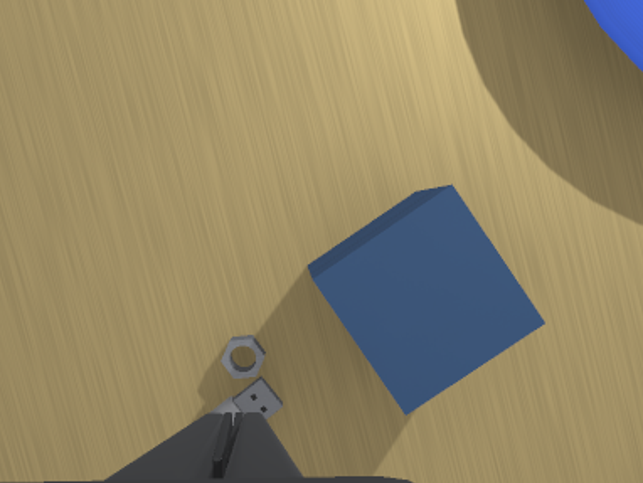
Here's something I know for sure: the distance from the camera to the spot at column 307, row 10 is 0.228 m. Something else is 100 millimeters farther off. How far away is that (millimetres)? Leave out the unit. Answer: 328
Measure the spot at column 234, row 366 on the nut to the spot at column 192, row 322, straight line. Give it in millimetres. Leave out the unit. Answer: 24
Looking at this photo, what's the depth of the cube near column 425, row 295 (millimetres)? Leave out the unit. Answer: 183
